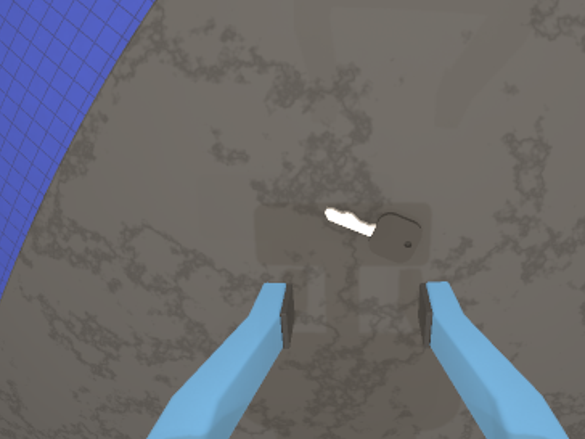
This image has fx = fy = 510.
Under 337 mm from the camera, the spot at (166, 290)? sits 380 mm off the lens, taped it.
No.
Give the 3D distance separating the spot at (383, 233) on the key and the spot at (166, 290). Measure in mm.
170 mm.
